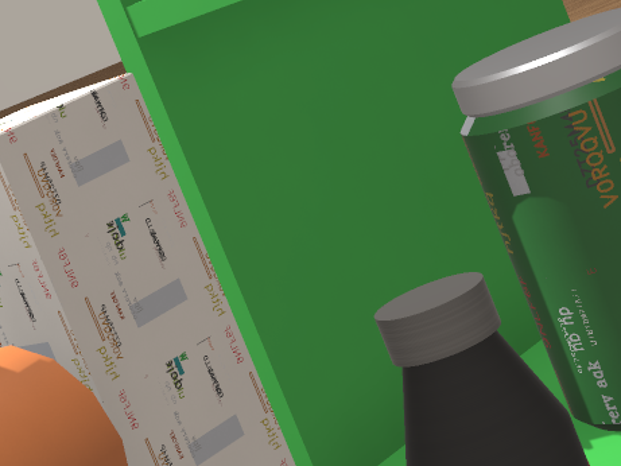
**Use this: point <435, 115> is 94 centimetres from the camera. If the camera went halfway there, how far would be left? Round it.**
47 centimetres

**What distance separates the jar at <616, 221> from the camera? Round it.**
76 centimetres

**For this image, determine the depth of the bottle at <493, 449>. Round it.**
52 centimetres

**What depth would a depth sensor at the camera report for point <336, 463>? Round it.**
86 centimetres

